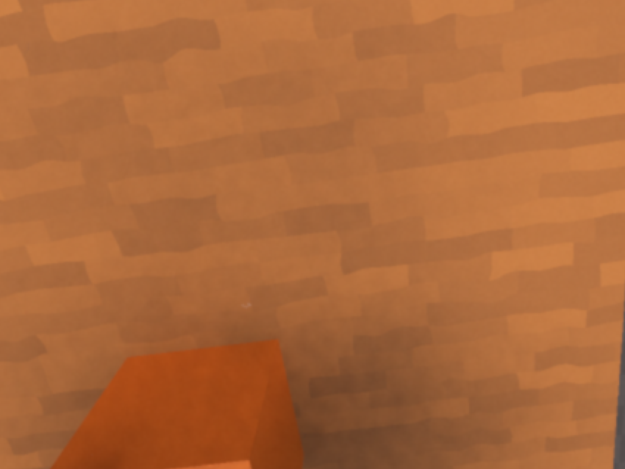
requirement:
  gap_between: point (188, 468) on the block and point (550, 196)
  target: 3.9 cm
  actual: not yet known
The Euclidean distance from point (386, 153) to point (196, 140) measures 5.9 cm.
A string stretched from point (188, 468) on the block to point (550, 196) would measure 13.3 cm.
